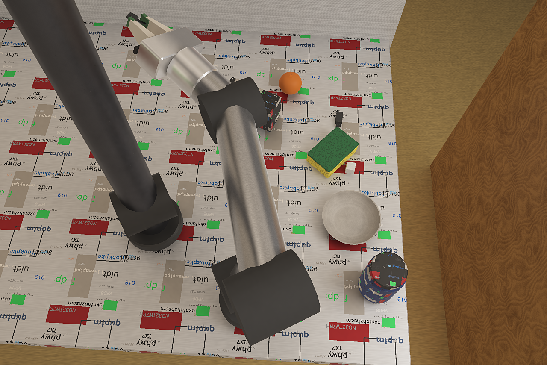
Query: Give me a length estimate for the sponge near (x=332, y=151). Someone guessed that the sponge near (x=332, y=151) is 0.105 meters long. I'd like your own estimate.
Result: 0.119 meters.
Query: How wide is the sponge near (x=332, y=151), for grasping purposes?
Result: 0.08 meters.
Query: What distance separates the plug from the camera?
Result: 1.259 meters.
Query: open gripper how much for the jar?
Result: 0.08 meters.
